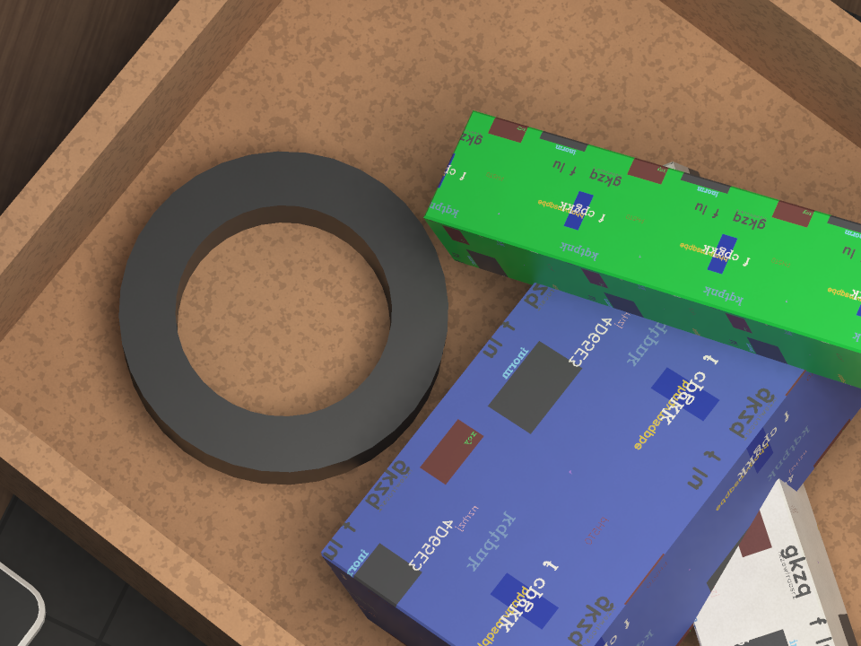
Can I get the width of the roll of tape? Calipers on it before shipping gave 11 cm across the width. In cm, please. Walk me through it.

Real size = 11.0 cm (given)
There's nothing to calculate: the width is 11.0 cm.
